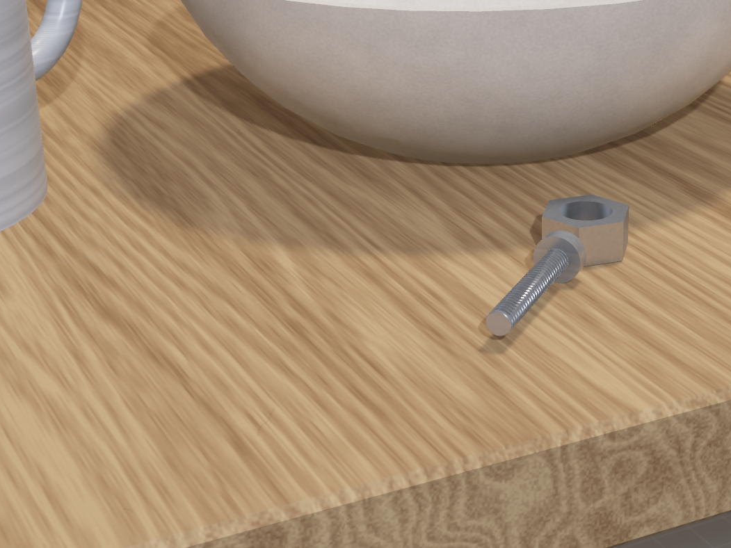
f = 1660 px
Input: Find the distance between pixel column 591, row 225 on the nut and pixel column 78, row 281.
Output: 12.1 cm
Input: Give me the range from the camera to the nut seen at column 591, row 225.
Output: 38.5 cm
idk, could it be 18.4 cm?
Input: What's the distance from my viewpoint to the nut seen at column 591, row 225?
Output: 38.5 cm
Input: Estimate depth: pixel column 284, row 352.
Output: 35.2 cm
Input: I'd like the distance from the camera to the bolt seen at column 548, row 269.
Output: 36.9 cm
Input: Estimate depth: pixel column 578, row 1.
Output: 54 cm
